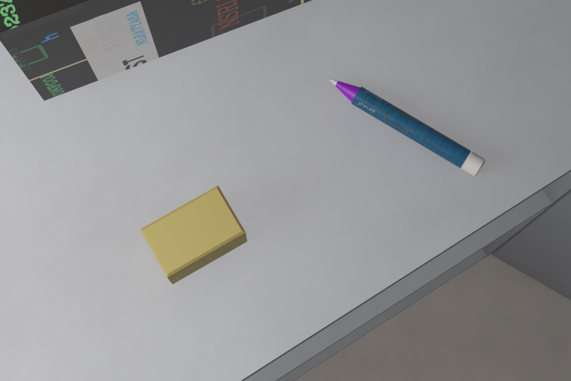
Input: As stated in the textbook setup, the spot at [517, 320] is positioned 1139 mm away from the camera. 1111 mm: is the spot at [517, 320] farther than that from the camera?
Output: yes
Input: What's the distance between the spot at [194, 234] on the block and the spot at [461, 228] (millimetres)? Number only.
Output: 147
